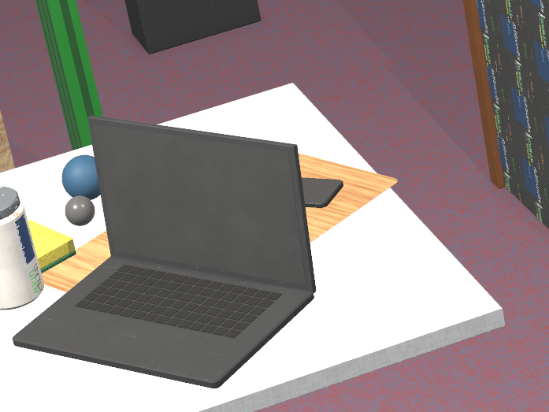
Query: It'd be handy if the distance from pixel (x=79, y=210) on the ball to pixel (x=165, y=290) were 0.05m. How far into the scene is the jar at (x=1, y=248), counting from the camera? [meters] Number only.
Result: 3.14
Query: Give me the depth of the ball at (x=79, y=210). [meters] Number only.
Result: 3.34
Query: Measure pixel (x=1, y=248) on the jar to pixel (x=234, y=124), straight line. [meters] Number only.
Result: 0.56
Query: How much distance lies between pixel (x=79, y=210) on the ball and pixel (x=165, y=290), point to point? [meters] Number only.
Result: 0.27
